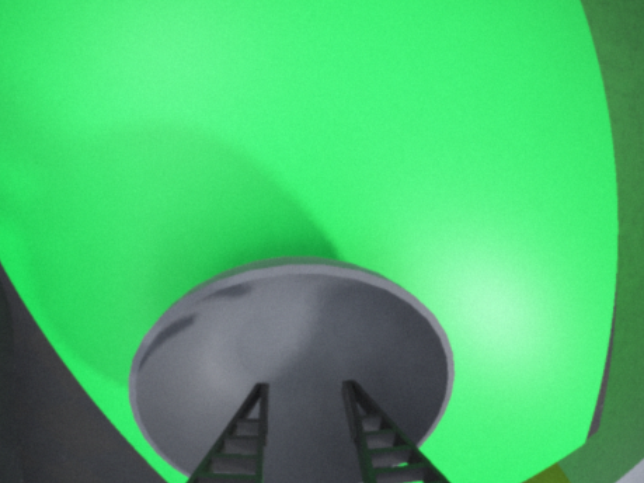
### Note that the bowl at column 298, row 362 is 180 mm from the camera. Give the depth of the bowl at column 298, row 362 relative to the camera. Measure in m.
0.18 m

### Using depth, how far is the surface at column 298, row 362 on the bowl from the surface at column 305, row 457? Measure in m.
~0.052 m

